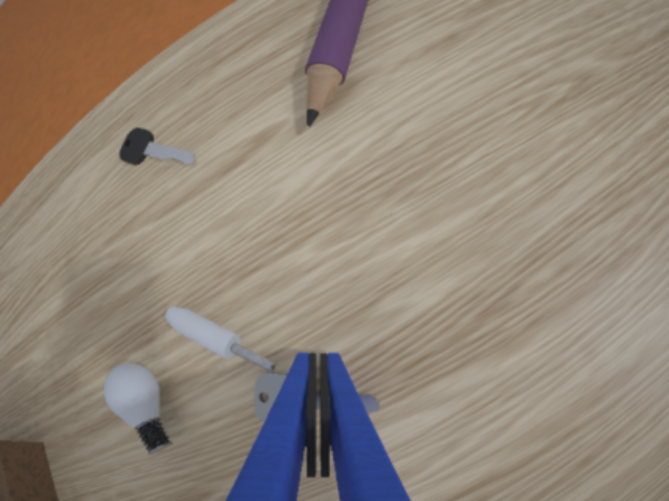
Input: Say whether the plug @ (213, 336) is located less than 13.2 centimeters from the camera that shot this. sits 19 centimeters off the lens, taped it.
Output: No
